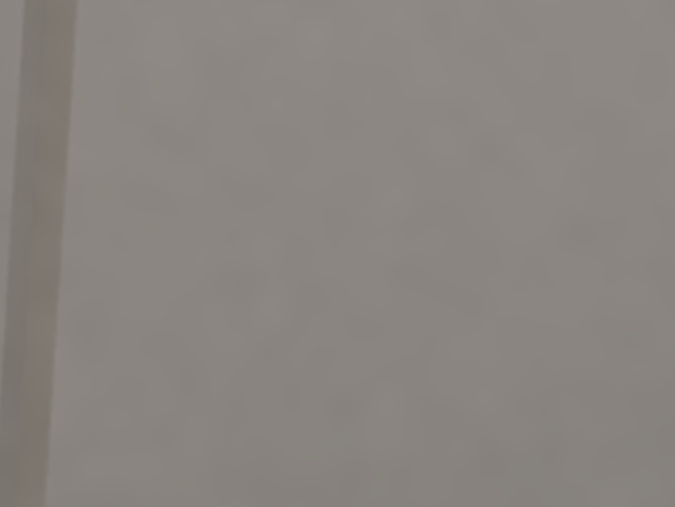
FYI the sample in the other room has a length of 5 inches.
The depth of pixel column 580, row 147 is 16 inches.
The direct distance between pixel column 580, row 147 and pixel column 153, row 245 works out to 3 inches.
